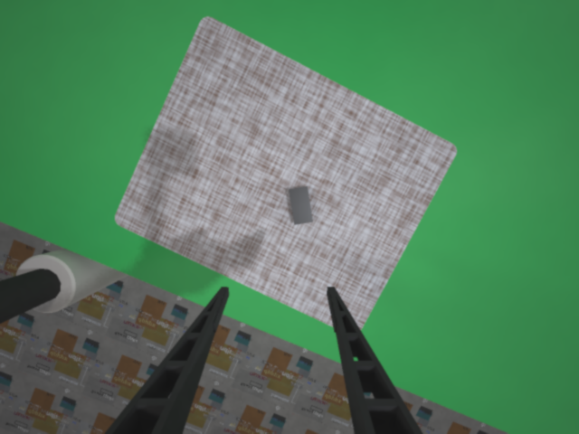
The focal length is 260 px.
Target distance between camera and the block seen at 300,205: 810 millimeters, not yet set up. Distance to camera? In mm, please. 378 millimeters
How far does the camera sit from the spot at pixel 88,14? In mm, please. 377 millimeters
